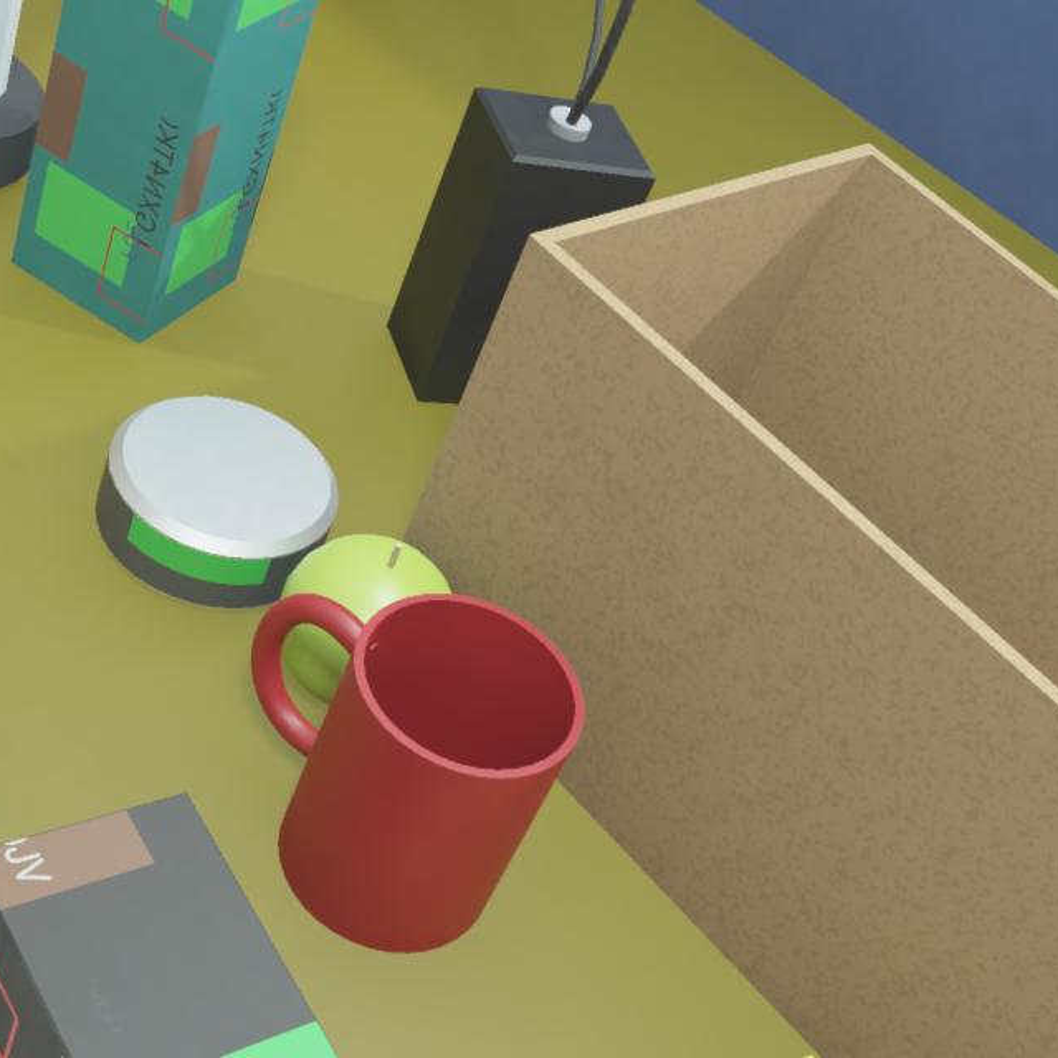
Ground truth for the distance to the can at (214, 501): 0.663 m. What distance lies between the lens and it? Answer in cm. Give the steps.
Depth = 66.3 cm (from the question)
No estimate is needed, so the answer is 66.3 cm.
